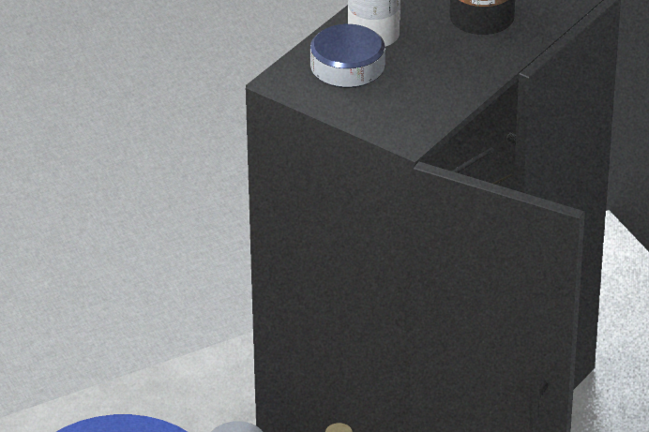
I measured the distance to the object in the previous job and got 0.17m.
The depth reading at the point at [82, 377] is 4.99m.
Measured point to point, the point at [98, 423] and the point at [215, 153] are 1.86m apart.
